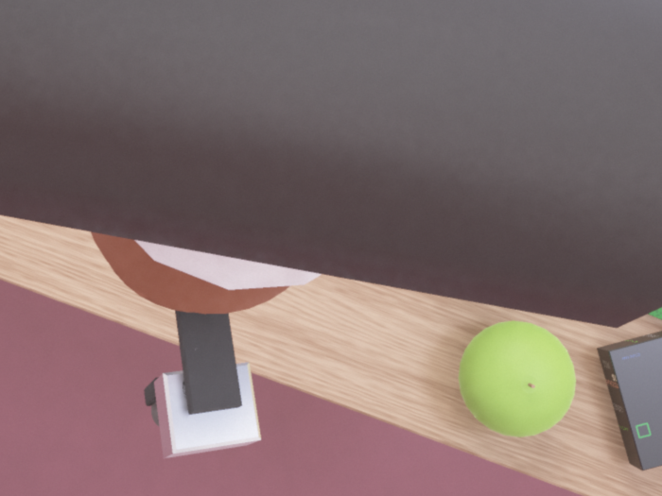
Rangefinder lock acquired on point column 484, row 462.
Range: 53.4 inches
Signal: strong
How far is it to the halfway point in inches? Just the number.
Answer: 26.7
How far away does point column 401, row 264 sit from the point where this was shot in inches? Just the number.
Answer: 4.7
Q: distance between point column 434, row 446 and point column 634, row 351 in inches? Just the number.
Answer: 32
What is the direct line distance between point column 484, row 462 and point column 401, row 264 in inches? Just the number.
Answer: 50.7
